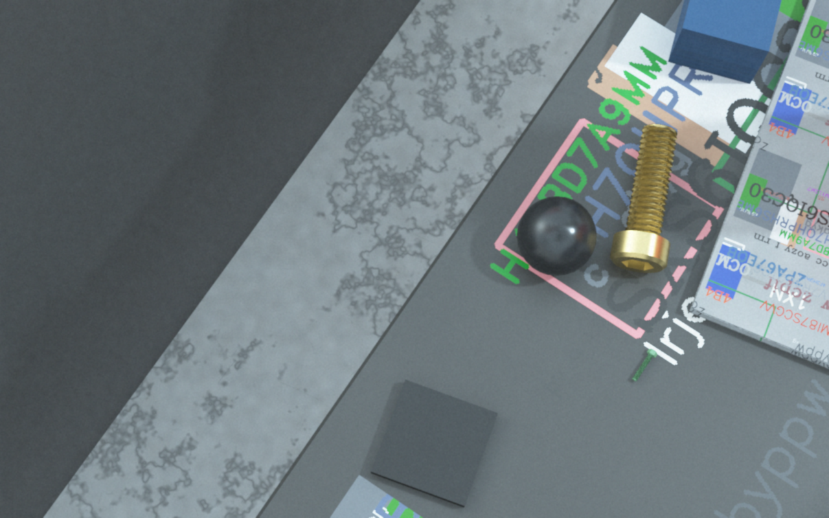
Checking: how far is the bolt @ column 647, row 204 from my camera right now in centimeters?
90.1 centimeters
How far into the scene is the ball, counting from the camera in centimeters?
87.6 centimeters
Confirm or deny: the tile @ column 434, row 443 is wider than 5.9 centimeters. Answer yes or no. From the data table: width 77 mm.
yes
